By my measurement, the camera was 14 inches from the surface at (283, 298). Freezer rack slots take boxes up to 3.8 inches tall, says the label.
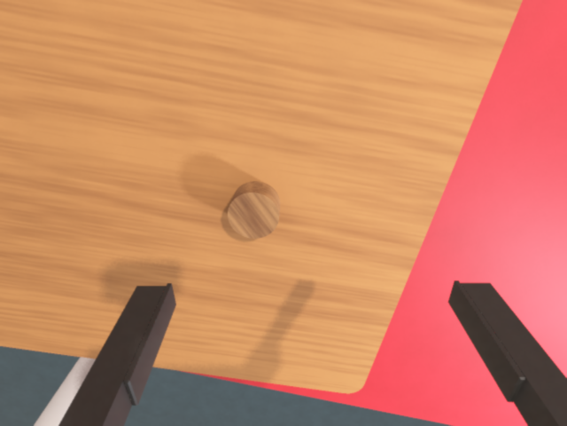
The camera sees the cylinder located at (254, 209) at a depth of 11.1 inches.
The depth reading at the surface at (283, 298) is 14 inches.
